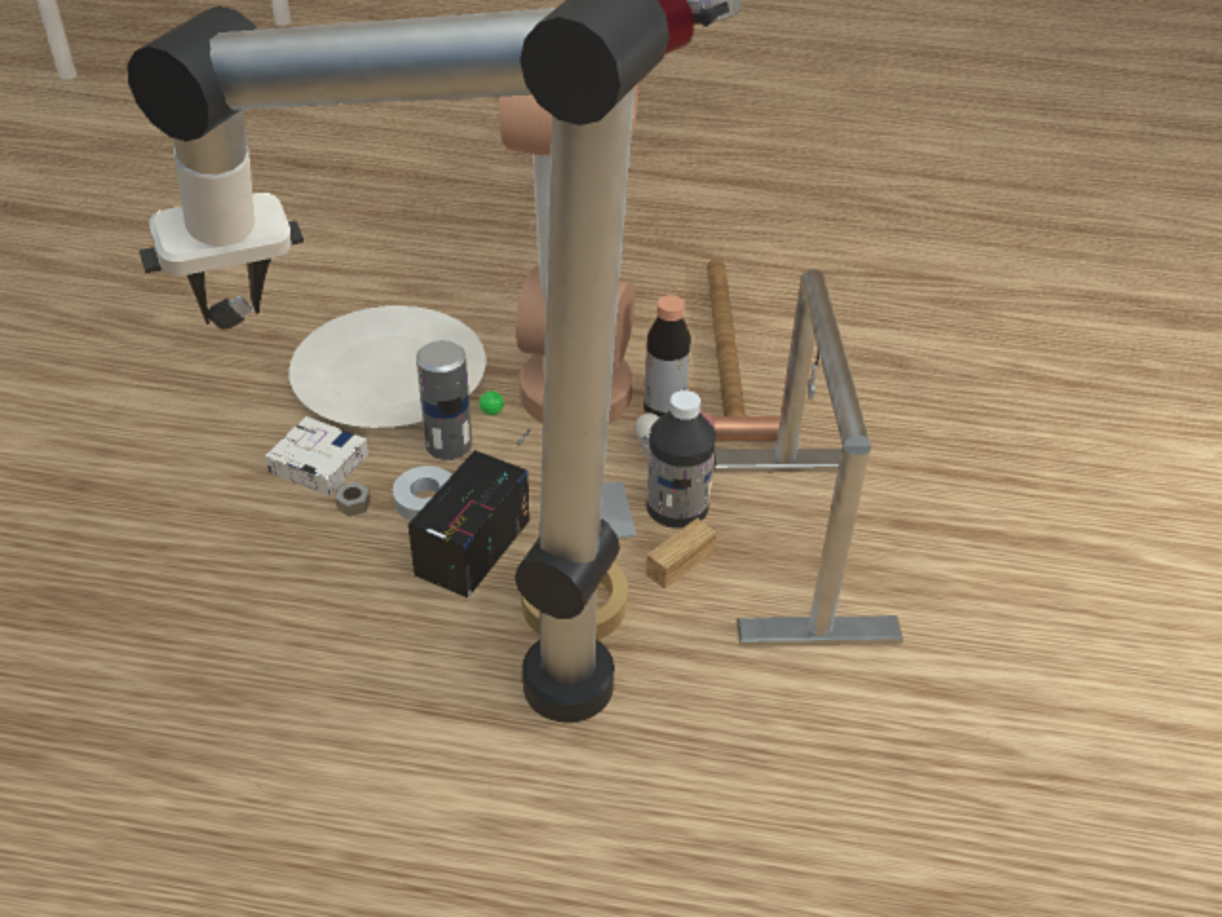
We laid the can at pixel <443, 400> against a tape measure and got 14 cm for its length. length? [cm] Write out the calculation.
True size: about 14.0 cm (given)
There's nothing to calculate: the length is 14.0 cm.
